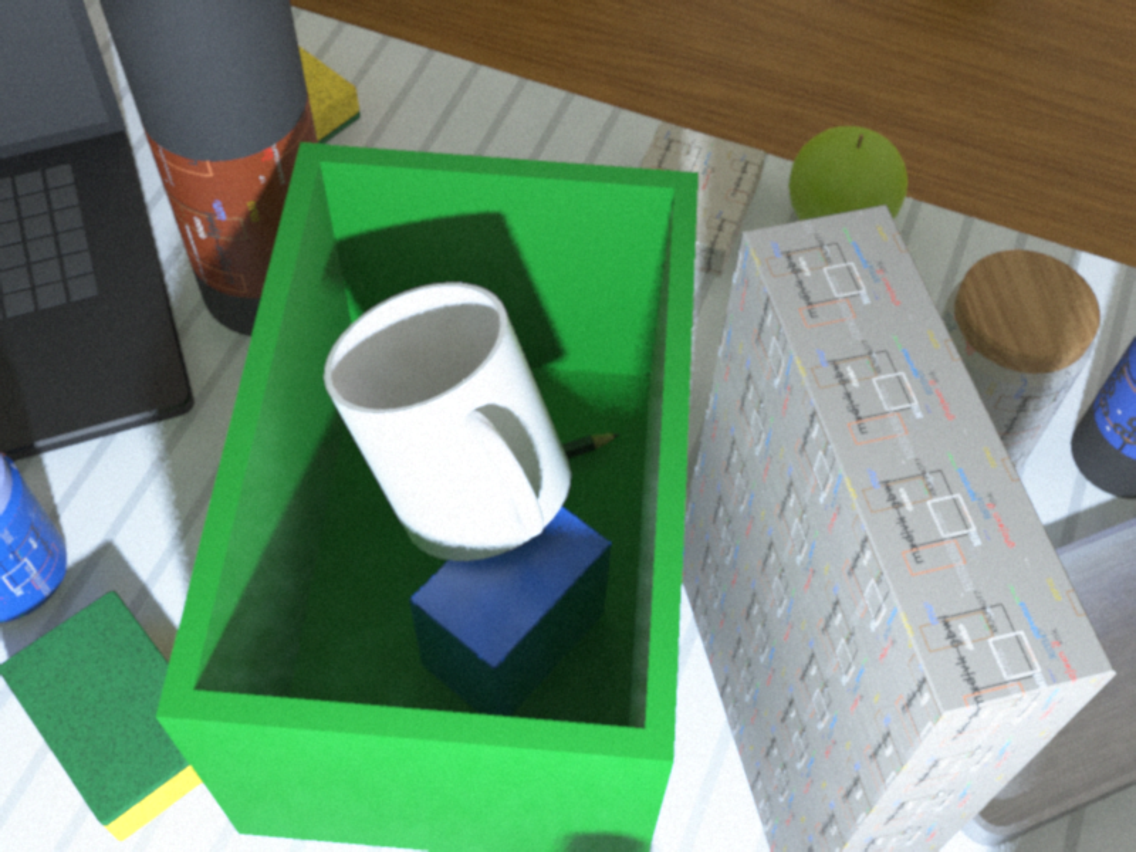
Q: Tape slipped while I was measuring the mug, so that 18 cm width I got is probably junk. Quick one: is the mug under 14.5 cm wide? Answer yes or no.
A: Yes.
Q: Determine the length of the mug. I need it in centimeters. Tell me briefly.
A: 13.1 cm end to end.
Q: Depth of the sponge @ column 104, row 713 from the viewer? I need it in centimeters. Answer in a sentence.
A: Its depth is about 65.8 cm.
